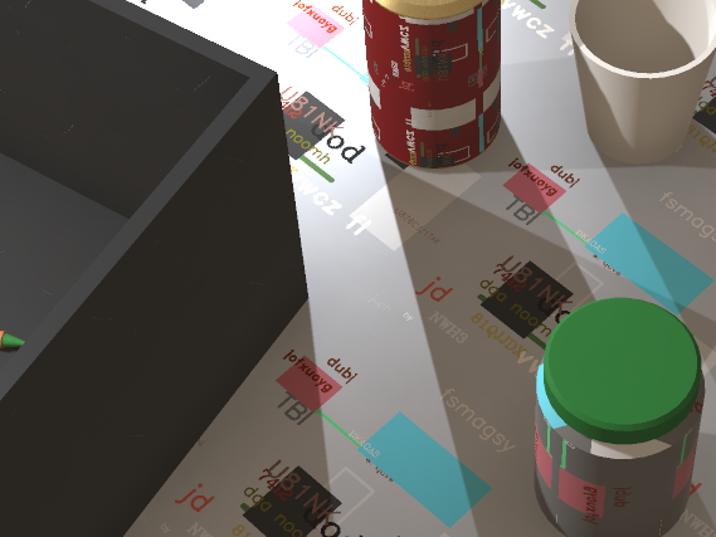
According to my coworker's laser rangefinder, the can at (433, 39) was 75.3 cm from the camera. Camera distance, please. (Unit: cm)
75.3

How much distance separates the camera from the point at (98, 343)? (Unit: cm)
65.5

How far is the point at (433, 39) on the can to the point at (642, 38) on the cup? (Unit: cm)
10.5

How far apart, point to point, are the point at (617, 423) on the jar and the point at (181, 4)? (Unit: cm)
31.2

